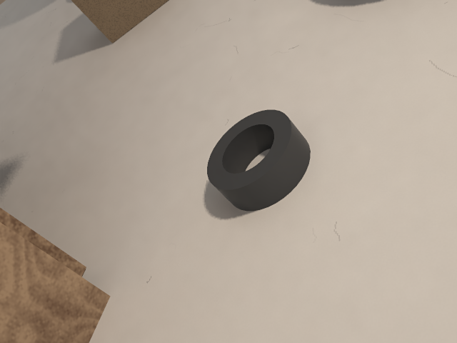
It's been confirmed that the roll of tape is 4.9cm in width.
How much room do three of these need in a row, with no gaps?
14.7cm
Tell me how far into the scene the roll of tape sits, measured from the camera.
26.5cm
